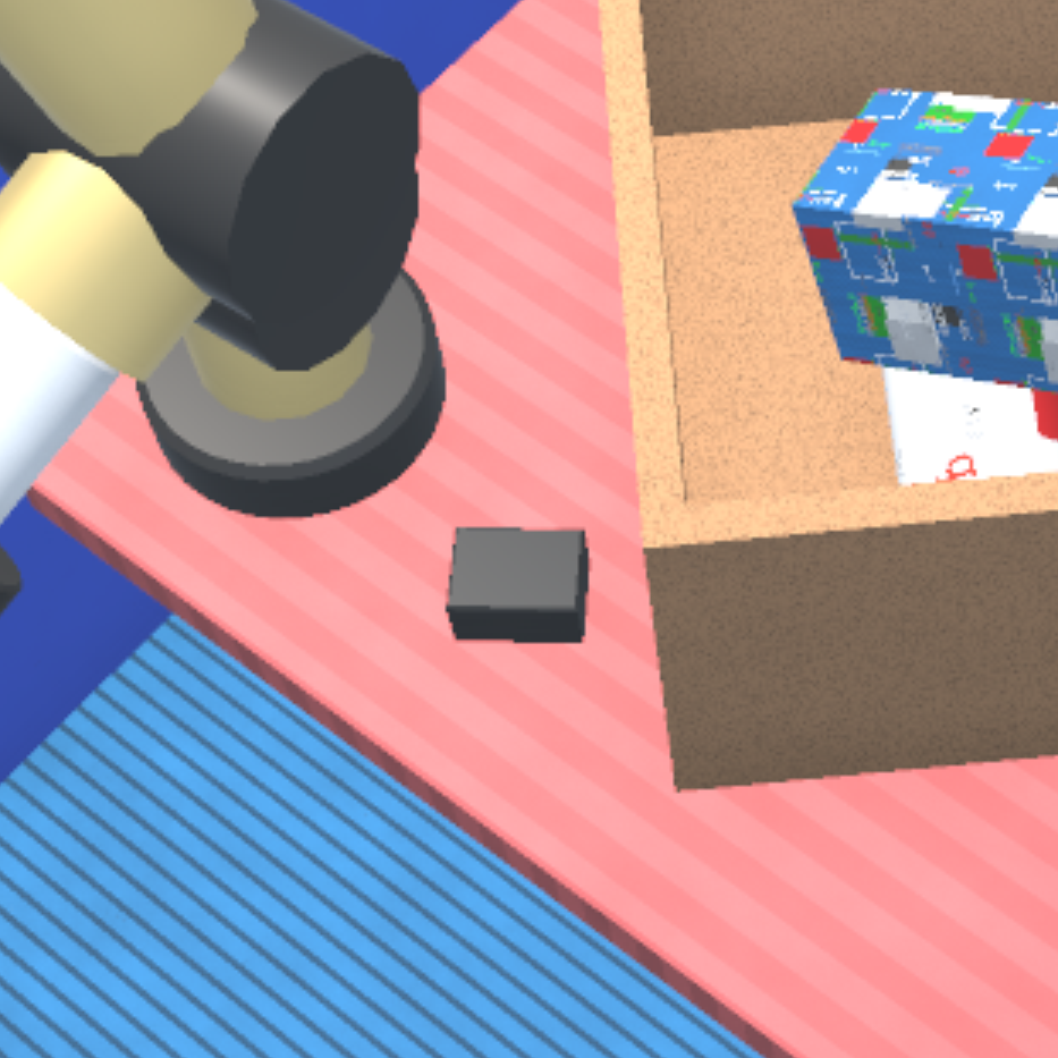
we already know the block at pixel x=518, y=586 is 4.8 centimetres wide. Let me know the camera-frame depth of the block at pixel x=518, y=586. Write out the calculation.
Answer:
Physical size: about 4.8 cm (given)
Edges: (450, 585), (586, 585)
Apparent size = 586 - 450 = 136 px
Focal length: about 2420 px
Depth = focal length * physical size / apparent size = 2420 * 4.8 / 136 = 85.4 cm
